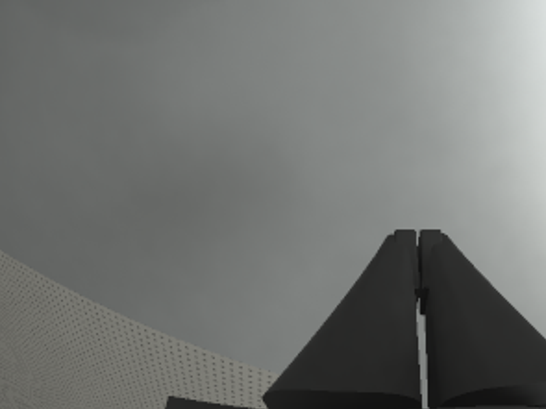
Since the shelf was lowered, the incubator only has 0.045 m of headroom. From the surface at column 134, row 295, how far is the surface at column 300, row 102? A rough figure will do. 0.24 m
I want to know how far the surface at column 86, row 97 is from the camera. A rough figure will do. 0.29 m
